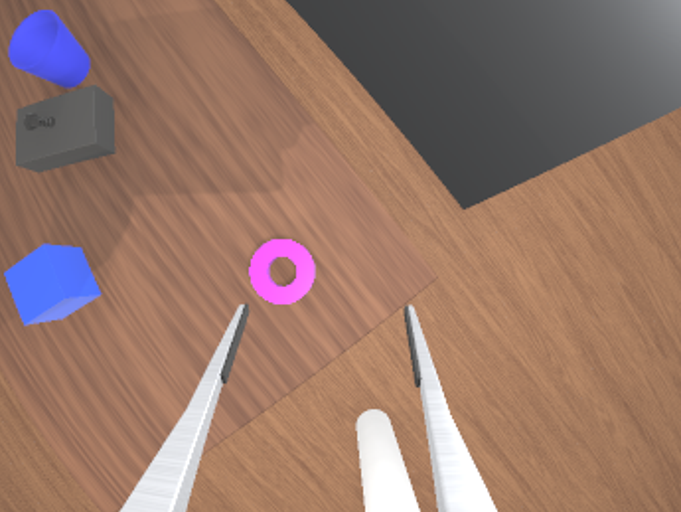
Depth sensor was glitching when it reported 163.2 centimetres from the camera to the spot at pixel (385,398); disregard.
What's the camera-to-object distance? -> About 116.2 centimetres.
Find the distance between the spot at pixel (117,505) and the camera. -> Around 48.4 centimetres.
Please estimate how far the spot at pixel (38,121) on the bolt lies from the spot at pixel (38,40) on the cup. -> It comes to 11.7 centimetres.
